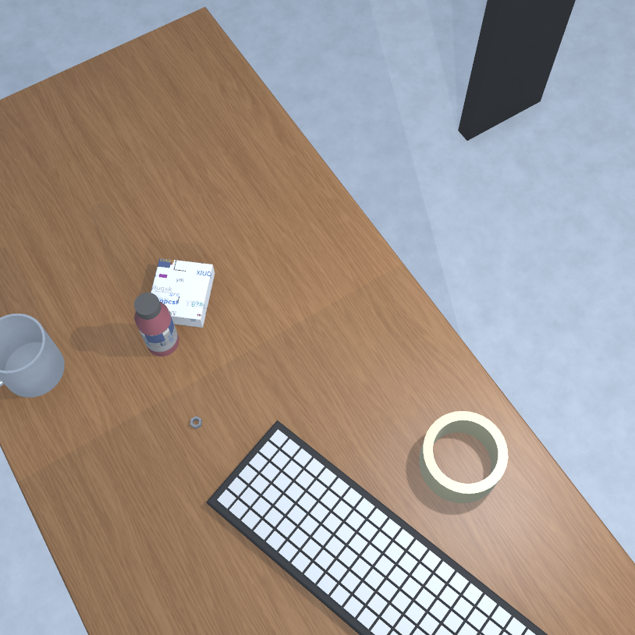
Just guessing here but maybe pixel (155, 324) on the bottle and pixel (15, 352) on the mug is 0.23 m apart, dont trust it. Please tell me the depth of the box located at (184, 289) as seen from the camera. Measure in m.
1.106

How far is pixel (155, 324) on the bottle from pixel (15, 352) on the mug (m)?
0.214

